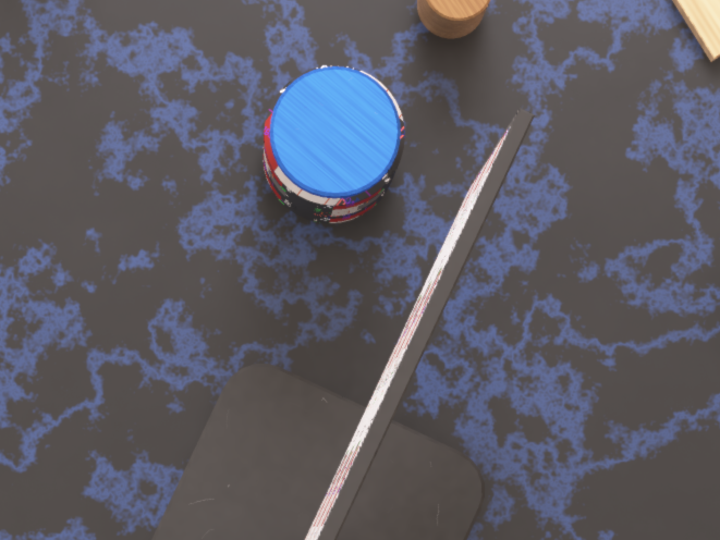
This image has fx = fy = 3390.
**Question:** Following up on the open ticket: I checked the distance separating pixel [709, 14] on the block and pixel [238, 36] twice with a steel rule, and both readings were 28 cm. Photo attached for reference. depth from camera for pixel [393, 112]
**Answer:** 187 cm

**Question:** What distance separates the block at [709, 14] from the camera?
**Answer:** 201 cm

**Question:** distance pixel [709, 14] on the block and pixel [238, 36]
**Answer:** 28 cm

